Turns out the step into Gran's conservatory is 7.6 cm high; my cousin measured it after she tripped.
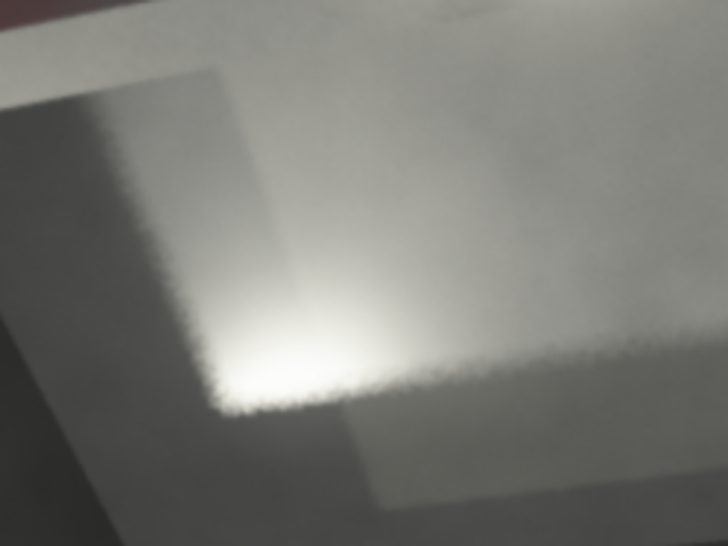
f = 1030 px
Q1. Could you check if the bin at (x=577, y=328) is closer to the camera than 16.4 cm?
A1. No

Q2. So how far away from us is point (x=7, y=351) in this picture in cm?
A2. 23 cm

